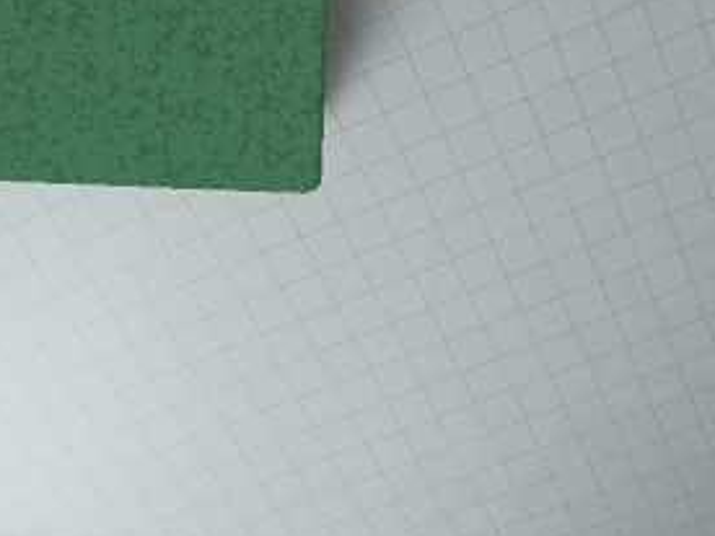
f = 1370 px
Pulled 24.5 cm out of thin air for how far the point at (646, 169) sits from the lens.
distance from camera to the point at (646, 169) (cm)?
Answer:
I'd estimate 31.9 cm.
